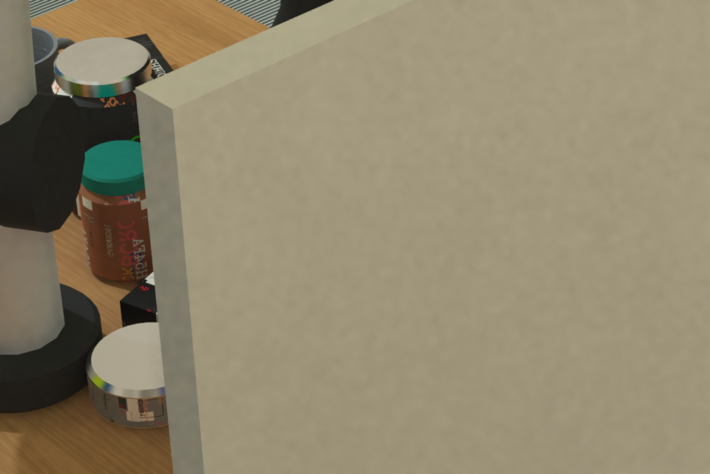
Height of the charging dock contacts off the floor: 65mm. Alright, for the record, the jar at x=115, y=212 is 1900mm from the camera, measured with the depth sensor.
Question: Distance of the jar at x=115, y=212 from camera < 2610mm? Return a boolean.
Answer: True

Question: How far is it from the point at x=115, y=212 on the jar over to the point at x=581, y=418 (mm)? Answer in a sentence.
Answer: The segment joining the point at x=115, y=212 on the jar and the point at x=581, y=418 has a length of 825mm.

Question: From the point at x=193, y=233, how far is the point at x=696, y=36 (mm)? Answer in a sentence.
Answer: In the real scene, the point at x=193, y=233 and the point at x=696, y=36 are separated by 369mm, point to point.

